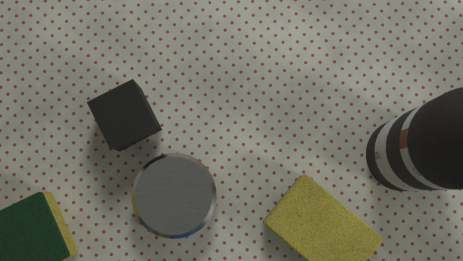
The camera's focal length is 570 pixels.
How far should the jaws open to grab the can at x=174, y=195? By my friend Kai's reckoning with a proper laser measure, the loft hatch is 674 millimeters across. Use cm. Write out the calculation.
Distance from the camera ≈ 56.8 cm
Endpoints: (143, 226), (204, 165)
Apparent size = √((204 − 143)² + (226 − 165)²) = 86 px
Actual size = distance from the camera × apparent size ÷ focal length = 56.8 × 86 ÷ 570 = 8.6 cm
